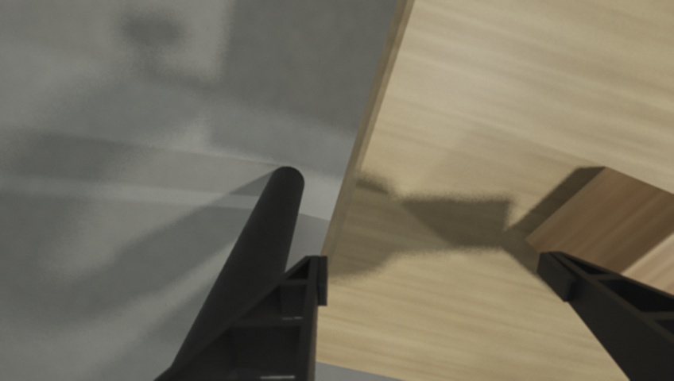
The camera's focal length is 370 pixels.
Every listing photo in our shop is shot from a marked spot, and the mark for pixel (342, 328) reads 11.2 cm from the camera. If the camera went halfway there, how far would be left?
5.6 cm

